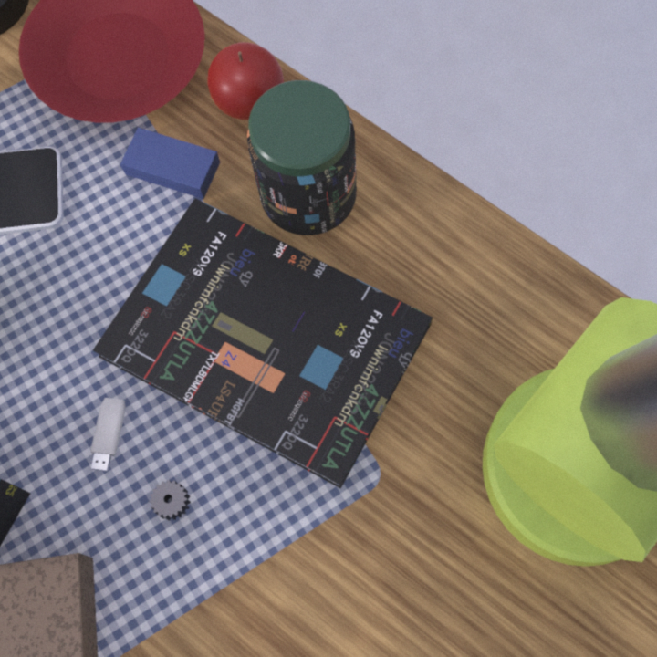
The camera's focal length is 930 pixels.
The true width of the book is 147 millimeters.
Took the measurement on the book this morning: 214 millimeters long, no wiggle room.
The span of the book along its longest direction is 214 millimeters.
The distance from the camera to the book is 705 millimeters.
